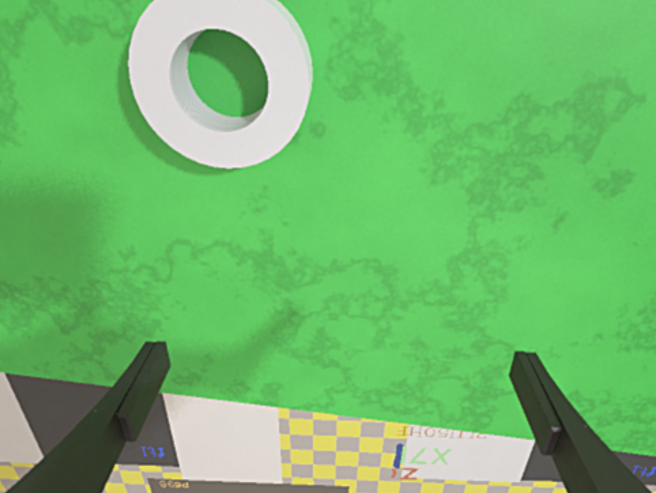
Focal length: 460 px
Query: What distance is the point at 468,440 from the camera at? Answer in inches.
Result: 10.3 inches
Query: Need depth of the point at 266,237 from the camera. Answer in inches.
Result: 7.8 inches
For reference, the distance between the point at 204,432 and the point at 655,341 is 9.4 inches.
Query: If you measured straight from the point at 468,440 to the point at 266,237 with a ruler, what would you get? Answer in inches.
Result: 6.6 inches
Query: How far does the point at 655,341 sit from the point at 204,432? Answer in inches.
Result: 9.4 inches
